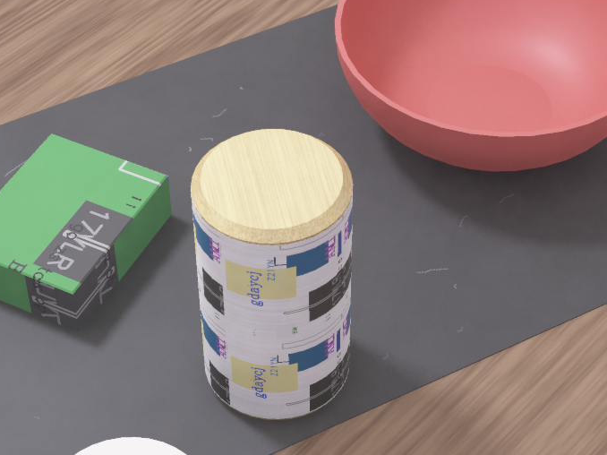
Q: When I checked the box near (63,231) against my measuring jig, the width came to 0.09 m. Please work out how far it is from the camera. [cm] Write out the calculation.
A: Actual span ≈ 9.0 cm (your figure)
Edges: (6, 184), (122, 275)
Span in pixels = √((122 − 6)² + (275 − 184)²) = 147 px
Focal length ≈ 1620 px
Distance from the camera = focal length × actual span ÷ span in pixels = 1620 × 9.0 ÷ 147 = 99.2 cm
